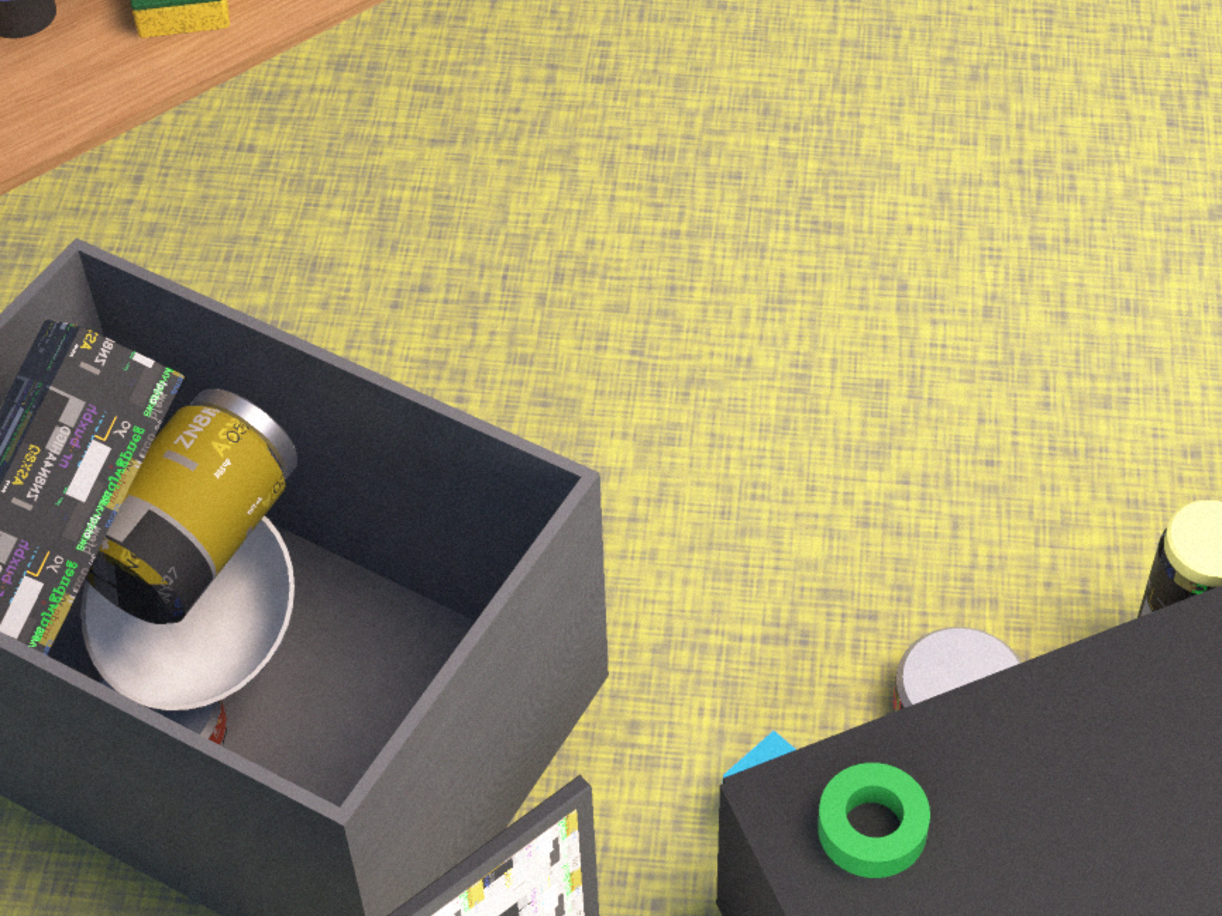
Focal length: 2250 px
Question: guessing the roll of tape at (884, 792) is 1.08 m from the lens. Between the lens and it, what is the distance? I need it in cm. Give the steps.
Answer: Physical span ≈ 6.0 cm
Edges: (820, 811), (928, 829)
Apparent span = √((928 − 820)² + (829 − 811)²) = 109 px
Distance from the camera = focal length × physical span ÷ apparent span = 2250 × 6.0 ÷ 109 = 123.9 cm
